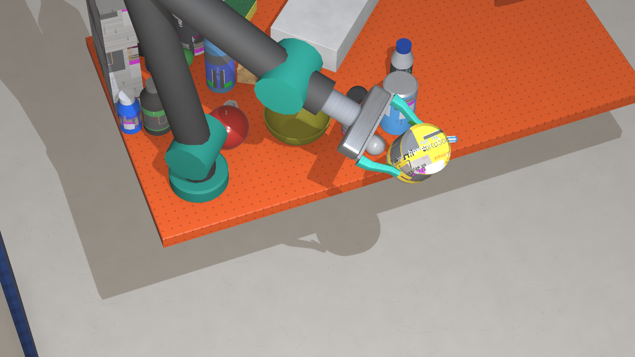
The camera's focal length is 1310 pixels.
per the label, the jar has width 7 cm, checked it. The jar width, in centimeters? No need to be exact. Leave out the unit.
7
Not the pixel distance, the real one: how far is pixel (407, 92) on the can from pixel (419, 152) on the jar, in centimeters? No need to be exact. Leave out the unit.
26
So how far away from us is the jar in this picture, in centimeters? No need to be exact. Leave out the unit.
153
